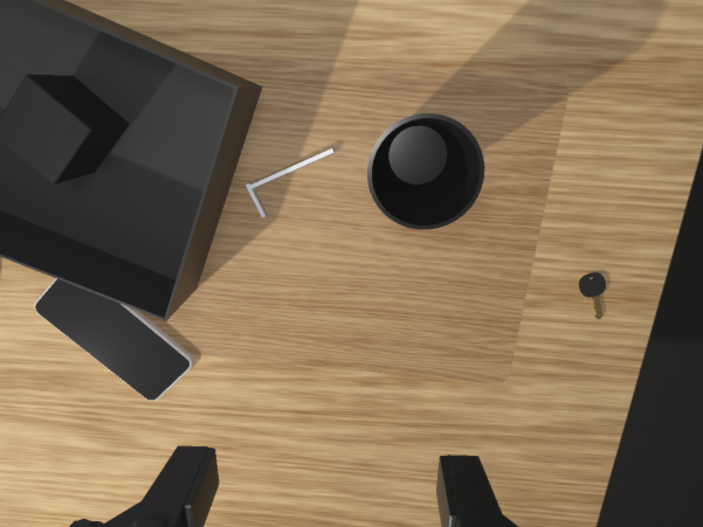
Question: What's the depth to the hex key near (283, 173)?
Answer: 41.3 cm.

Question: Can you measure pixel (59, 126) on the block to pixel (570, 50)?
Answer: 39.2 cm.

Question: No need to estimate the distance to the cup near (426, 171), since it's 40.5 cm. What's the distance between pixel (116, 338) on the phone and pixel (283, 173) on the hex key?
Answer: 24.2 cm.

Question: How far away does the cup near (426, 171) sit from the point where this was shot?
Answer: 40.5 cm.

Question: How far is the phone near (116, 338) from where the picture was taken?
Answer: 48.1 cm.

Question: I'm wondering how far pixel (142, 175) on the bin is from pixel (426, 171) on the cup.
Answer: 24.9 cm.

